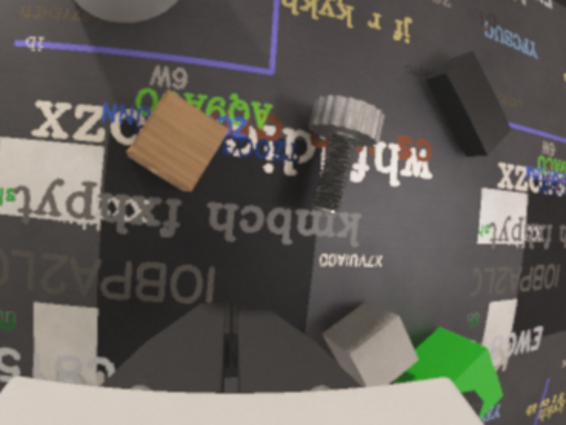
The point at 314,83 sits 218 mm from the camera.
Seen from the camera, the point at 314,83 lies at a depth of 218 mm.
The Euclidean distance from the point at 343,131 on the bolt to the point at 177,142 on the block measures 78 mm.
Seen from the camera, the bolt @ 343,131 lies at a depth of 198 mm.
